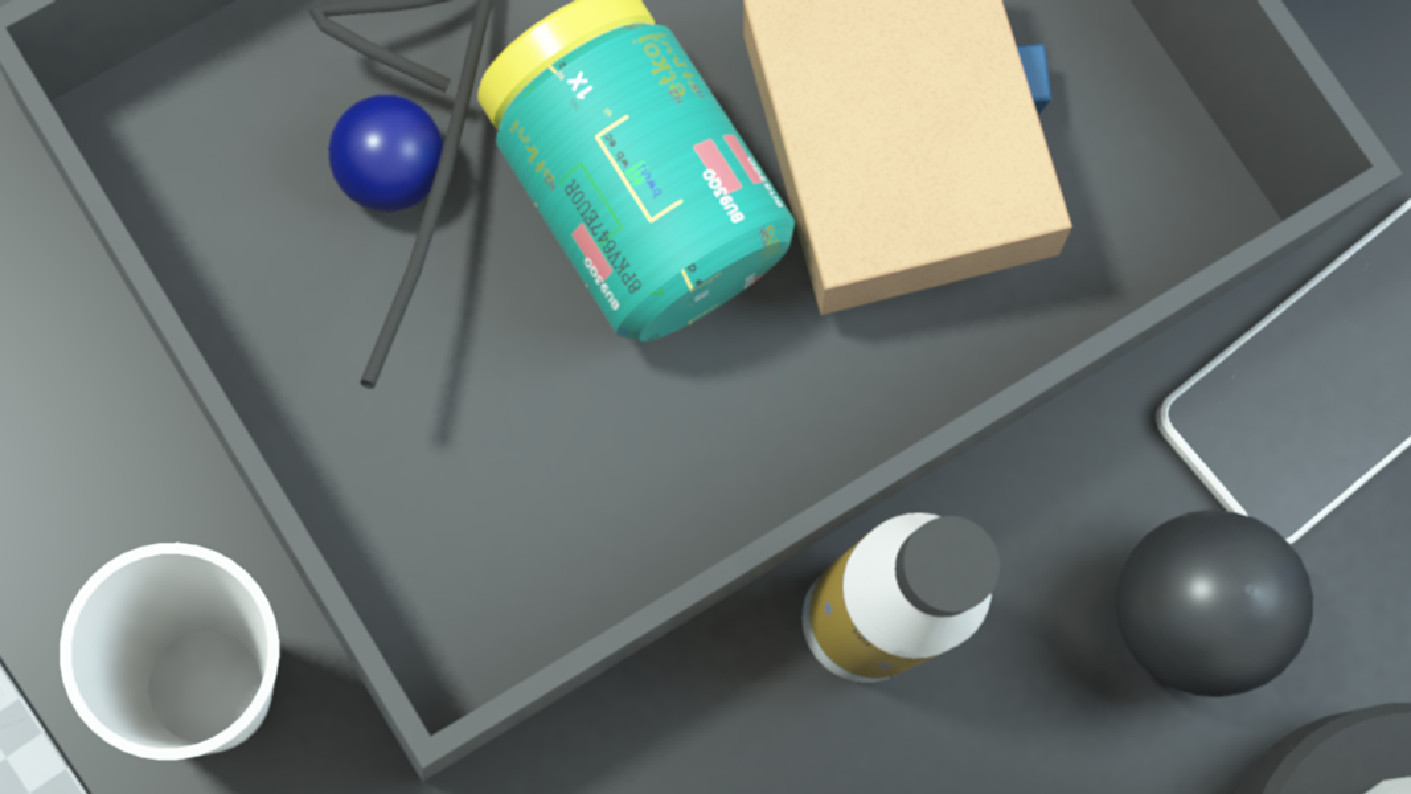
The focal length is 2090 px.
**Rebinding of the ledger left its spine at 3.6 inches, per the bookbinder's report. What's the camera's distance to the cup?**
The camera sees the cup at a depth of 29.7 inches.

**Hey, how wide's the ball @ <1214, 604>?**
Measured across, the ball @ <1214, 604> comes to 2.5 inches.

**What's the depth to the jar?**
The jar sits 28.3 inches from the camera.

